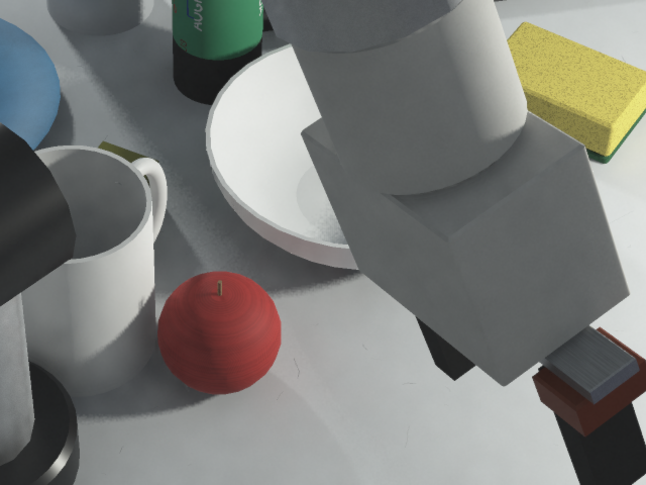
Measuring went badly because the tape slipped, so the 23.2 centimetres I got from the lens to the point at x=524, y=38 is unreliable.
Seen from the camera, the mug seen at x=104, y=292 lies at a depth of 101.6 centimetres.
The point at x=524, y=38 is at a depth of 125.9 centimetres.
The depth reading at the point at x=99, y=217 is 109 centimetres.
